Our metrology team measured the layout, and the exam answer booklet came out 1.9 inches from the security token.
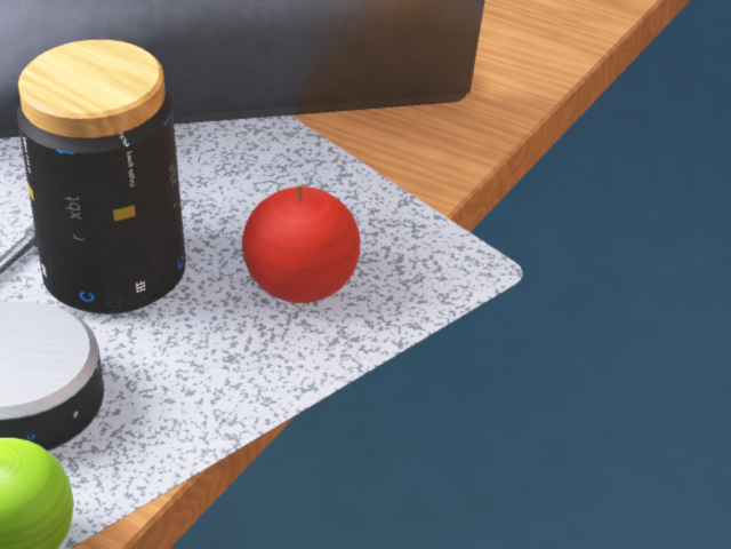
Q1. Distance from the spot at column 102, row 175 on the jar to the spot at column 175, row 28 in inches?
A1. about 6 inches

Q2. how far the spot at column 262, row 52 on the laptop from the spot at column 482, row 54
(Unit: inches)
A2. about 7 inches

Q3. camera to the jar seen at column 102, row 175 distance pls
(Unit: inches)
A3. about 34 inches

